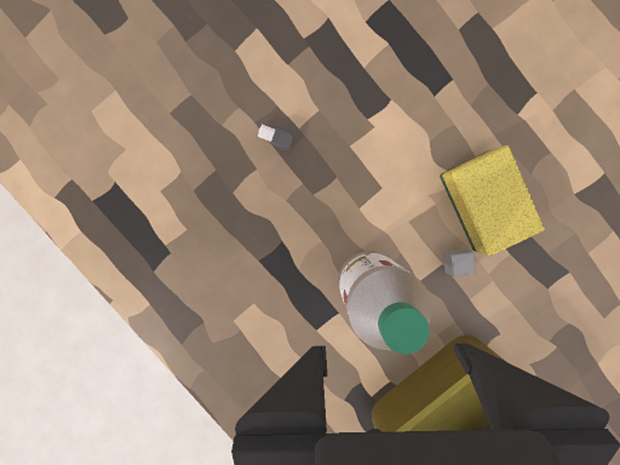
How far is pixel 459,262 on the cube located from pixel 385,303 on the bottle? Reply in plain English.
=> I get 13.3 cm.
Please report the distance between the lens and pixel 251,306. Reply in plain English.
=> About 33.8 cm from the camera.
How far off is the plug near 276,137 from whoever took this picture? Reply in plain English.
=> The plug near 276,137 sits about 30.9 cm away.
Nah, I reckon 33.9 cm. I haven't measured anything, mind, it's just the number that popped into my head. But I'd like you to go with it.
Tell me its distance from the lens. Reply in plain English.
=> The depth is 30.9 cm.
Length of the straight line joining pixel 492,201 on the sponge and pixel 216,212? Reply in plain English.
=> Close to 26.9 cm.
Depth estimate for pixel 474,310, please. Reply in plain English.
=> The depth is 33.7 cm.
